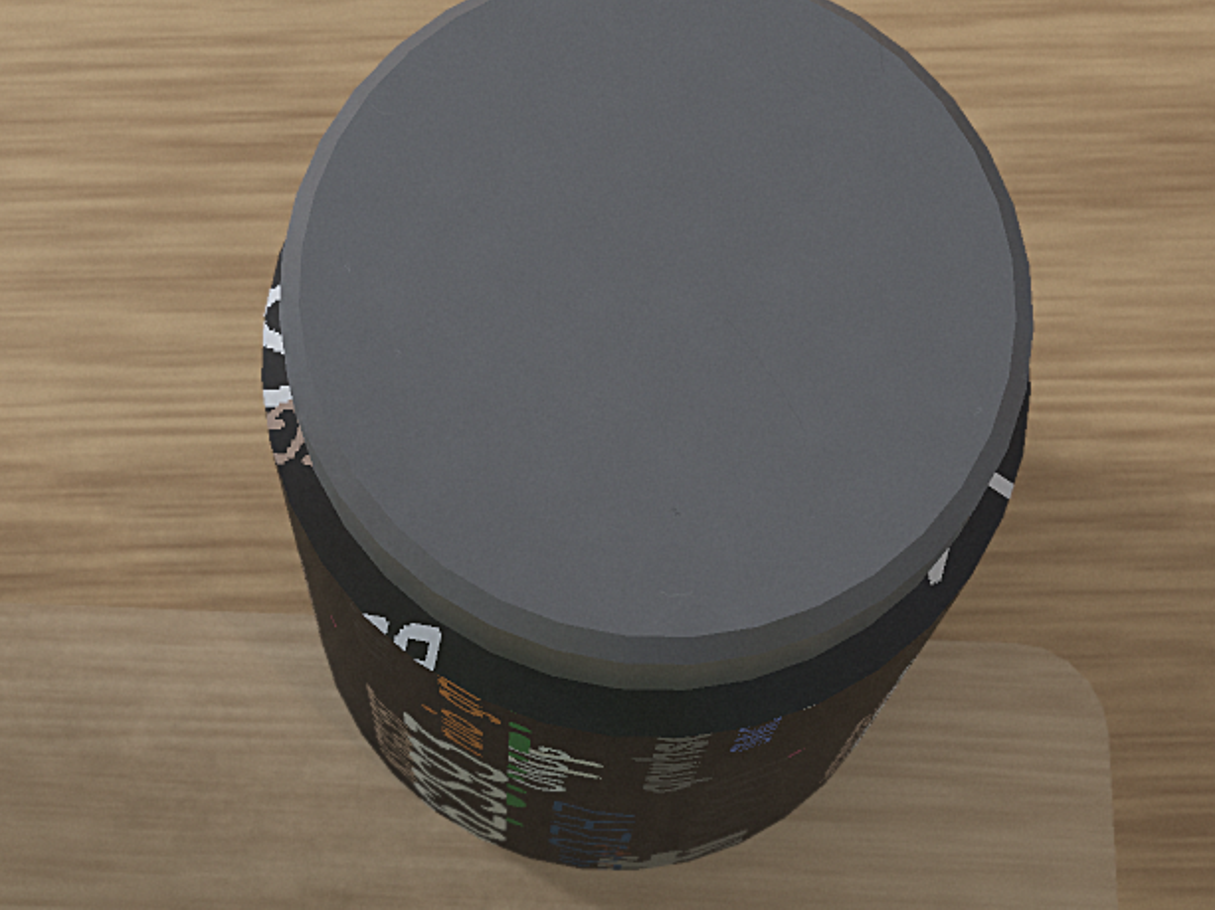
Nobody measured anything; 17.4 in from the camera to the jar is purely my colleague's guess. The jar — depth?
9.6 in
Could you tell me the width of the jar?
2.9 in
